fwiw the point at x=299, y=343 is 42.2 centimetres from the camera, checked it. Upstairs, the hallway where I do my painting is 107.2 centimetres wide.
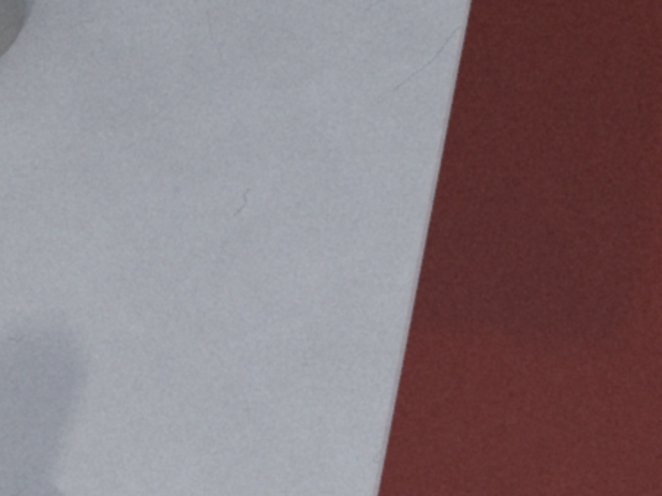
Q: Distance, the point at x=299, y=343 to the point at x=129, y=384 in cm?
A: roughly 5 cm
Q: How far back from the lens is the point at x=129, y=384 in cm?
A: roughly 41.8 cm
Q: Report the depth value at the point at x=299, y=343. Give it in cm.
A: 42.2 cm
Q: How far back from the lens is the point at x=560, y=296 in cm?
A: roughly 111.9 cm
